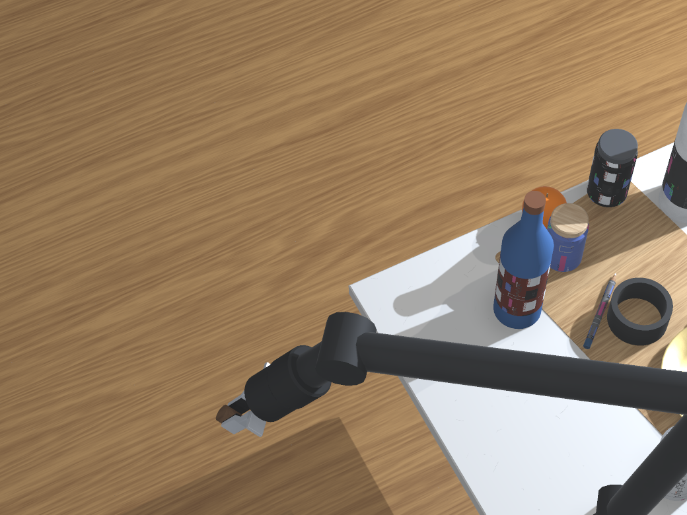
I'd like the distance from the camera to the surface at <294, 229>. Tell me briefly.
About 3.21 m.
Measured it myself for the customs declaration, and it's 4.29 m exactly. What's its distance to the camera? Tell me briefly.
It's 4.29 m away.
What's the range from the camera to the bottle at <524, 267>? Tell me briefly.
The depth is 2.75 m.
